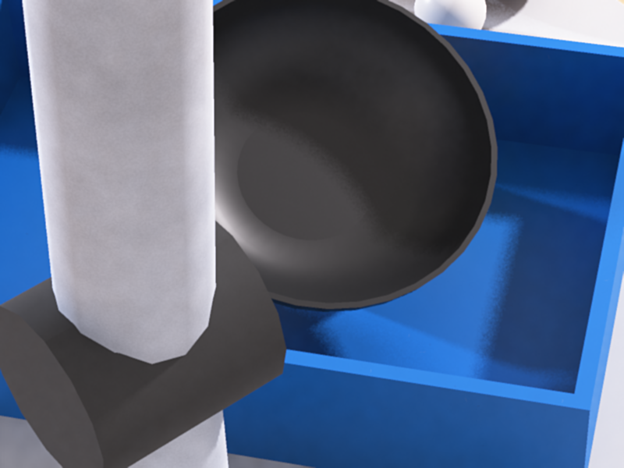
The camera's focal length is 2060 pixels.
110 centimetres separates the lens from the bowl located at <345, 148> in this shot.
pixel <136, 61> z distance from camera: 67.8 centimetres.
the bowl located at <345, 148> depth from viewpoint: 110 centimetres.
